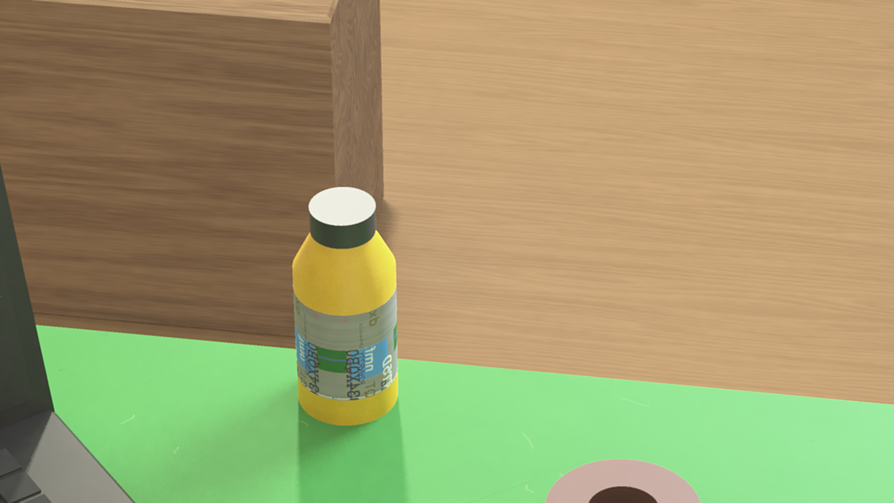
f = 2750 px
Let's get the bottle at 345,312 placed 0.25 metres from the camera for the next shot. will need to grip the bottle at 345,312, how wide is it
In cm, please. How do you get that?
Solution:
Distance: about 125.1 cm
Edge pixels: (294, 307), (396, 304)
Size in the image = sqrt((396 - 294)^2 + (307 - 304)^2) = 102 px
Physical size = distance * size in the image / focal length = 125.1 * 102 / 2750 = 4.6 cm
